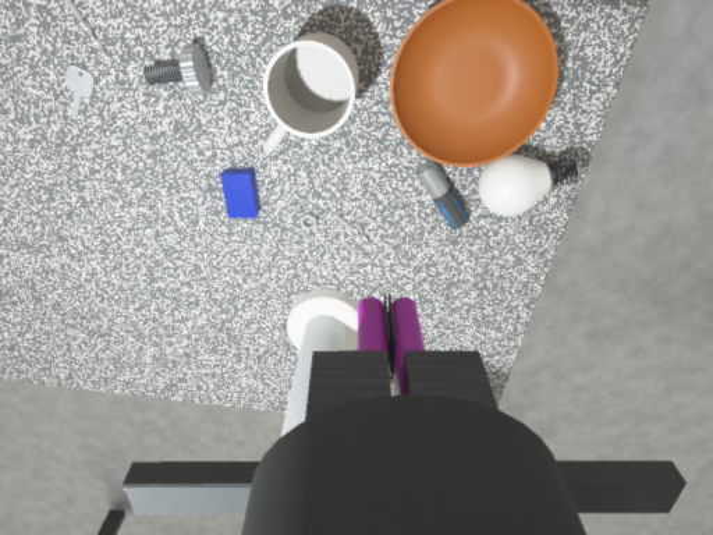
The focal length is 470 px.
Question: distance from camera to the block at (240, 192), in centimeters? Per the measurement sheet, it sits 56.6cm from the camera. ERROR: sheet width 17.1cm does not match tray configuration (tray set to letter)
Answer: 56.6cm

